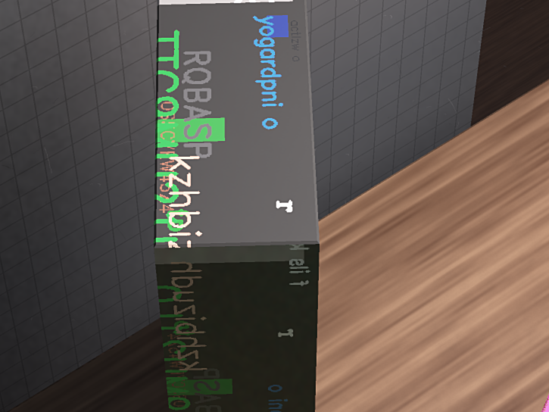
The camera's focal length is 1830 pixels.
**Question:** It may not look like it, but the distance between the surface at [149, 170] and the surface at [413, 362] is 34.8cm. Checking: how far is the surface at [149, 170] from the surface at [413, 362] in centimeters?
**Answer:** 34.8cm

